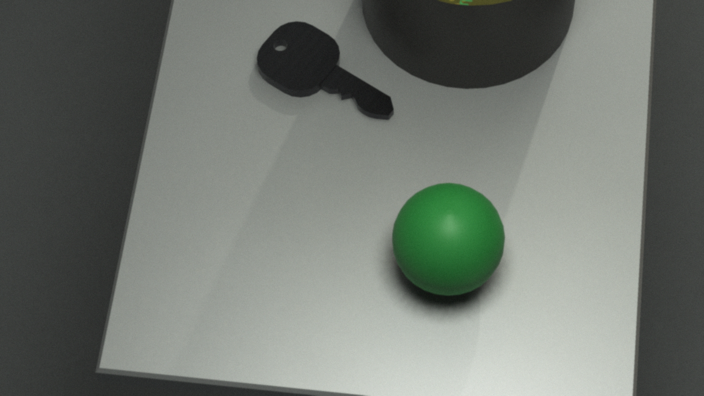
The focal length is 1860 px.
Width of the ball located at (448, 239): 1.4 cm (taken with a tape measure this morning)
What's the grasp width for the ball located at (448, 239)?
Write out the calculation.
Real size ≈ 1.4 cm (given)
There's nothing to calculate: the width is 1.4 cm.
